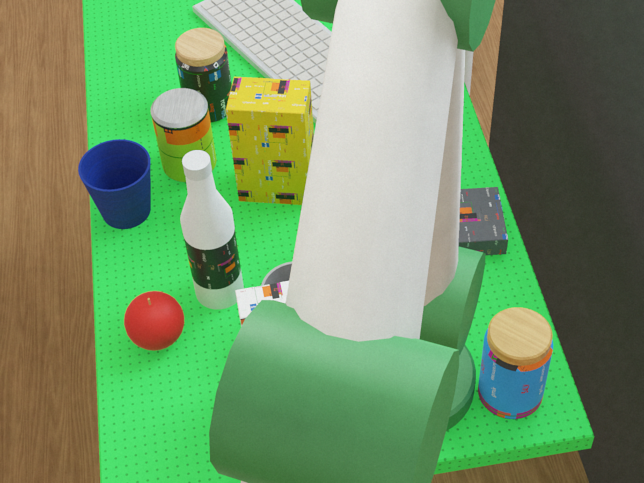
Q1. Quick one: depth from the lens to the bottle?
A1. 125.6 cm.

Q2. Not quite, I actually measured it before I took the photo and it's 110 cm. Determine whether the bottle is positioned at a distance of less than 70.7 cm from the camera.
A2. No.

